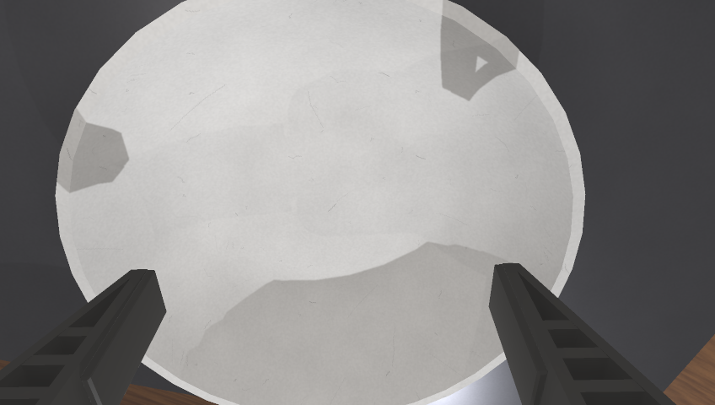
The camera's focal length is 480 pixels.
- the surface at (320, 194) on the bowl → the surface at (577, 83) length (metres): 0.082
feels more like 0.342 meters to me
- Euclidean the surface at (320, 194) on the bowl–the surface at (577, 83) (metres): 0.082
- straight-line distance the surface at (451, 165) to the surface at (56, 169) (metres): 0.119
